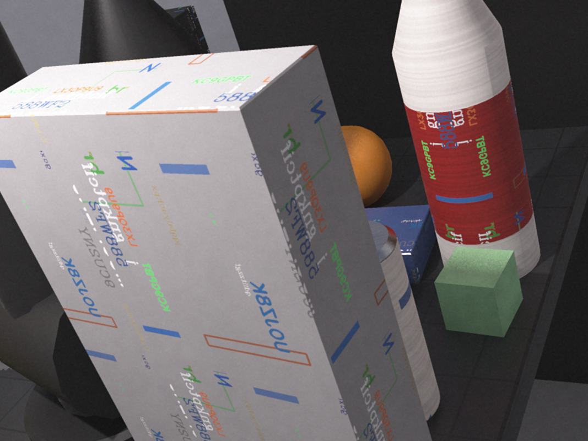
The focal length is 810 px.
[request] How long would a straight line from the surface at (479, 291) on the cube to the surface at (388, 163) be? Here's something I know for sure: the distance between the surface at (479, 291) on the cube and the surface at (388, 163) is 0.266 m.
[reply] 0.266 m
